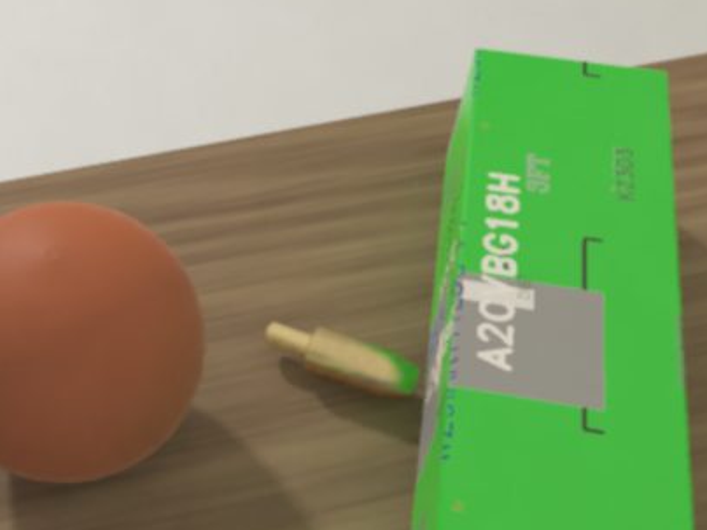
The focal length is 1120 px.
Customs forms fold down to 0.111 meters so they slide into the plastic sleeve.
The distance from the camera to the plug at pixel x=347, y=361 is 0.251 meters.
